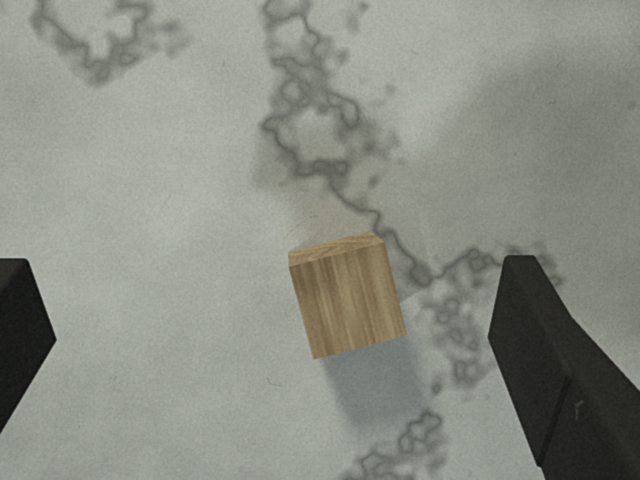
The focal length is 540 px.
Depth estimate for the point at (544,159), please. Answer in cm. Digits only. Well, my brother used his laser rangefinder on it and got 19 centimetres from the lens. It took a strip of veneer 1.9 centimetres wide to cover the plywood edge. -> 19
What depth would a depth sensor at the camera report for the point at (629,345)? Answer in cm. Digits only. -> 20
